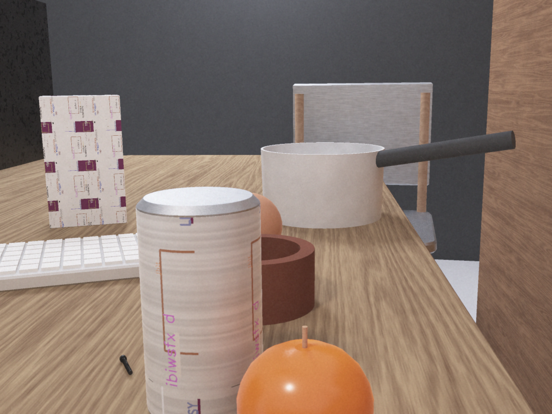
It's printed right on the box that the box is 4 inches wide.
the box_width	4 inches
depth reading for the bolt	16 inches
